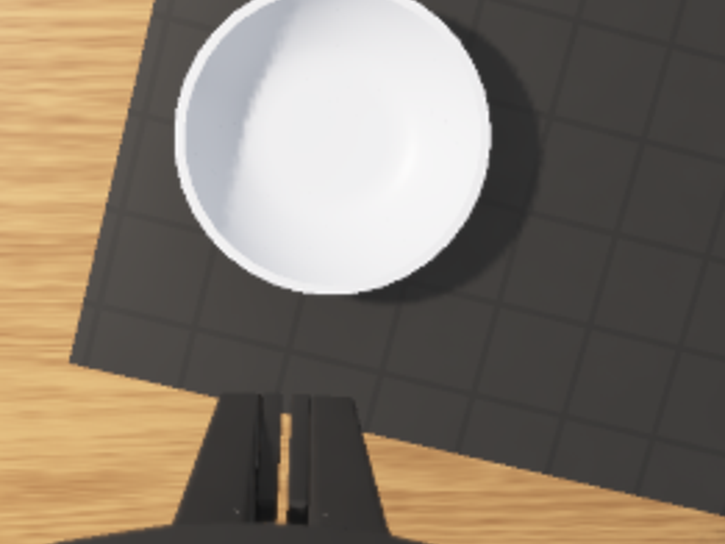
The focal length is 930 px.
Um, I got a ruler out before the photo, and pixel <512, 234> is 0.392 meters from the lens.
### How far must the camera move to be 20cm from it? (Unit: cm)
19.2cm

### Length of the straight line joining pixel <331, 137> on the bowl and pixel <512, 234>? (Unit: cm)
8.6cm

